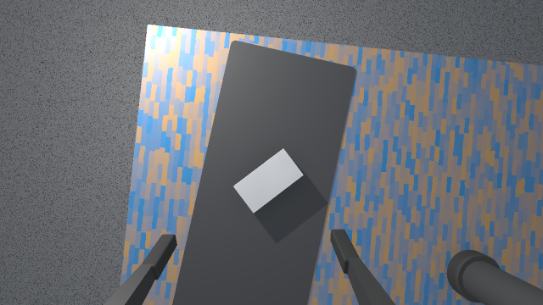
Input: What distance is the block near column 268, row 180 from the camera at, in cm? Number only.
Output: 38.8
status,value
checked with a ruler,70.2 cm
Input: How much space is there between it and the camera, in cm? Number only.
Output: 70.2
